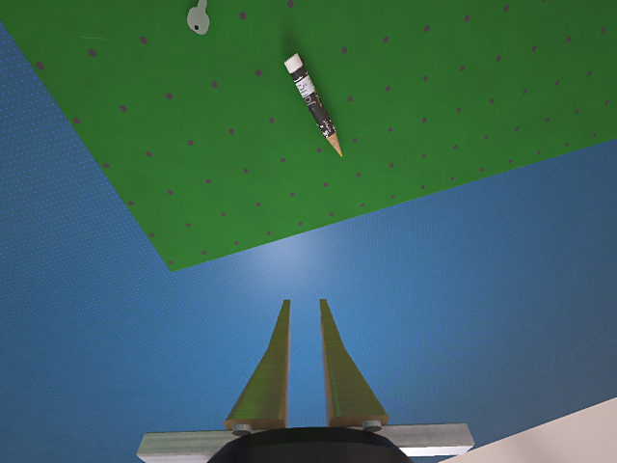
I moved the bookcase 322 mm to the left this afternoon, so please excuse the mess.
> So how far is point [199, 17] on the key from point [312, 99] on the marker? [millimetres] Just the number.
134
